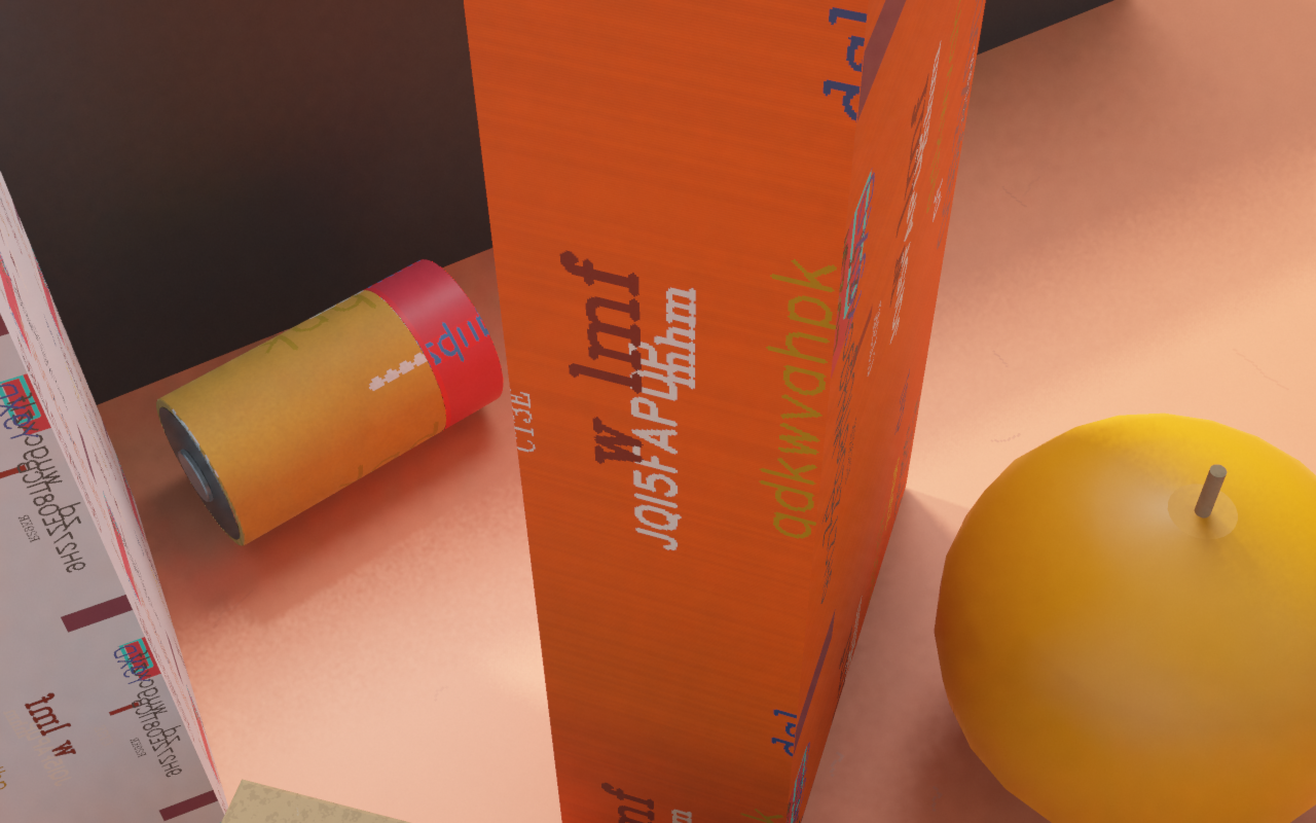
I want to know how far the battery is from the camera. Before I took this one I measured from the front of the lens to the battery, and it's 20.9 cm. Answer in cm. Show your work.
Distance ≈ 20.9 cm (given)
There's nothing to calculate: the depth is 20.9 cm.
